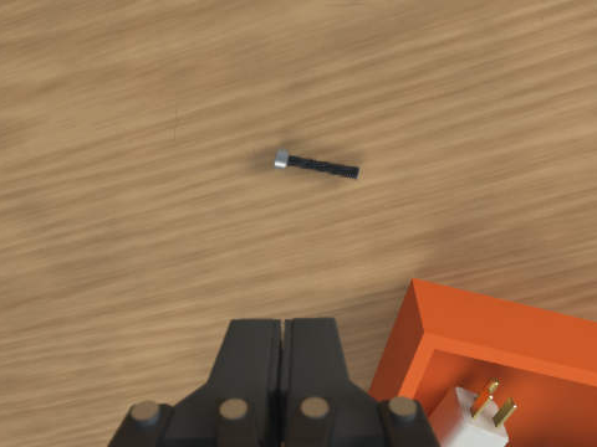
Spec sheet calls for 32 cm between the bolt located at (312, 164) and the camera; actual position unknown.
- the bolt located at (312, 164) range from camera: 22 cm
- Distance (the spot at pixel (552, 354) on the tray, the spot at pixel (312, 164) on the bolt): 12 cm
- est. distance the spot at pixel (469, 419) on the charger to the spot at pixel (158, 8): 22 cm
